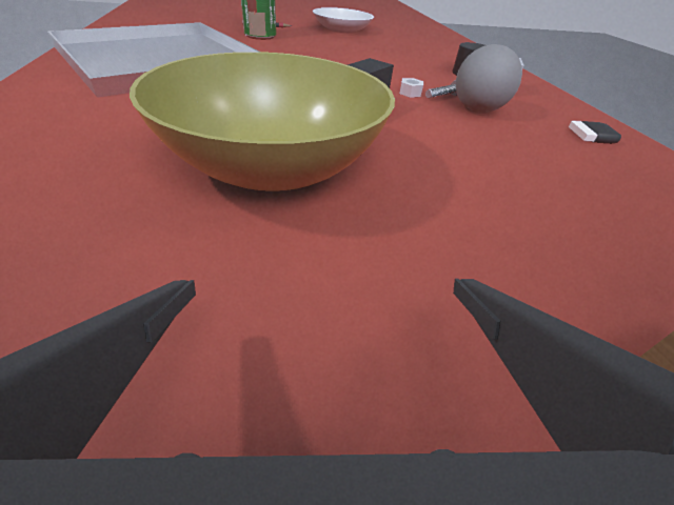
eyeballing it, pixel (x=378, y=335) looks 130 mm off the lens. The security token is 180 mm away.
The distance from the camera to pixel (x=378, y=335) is 165 mm.
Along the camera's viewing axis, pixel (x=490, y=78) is 349 mm out.
